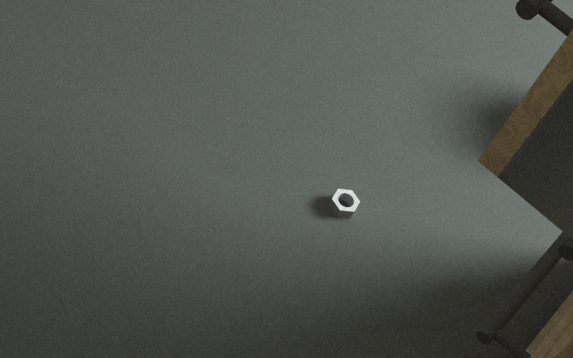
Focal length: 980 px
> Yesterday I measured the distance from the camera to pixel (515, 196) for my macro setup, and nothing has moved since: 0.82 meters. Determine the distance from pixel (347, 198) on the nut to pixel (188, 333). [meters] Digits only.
0.174
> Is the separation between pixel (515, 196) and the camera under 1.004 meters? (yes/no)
yes
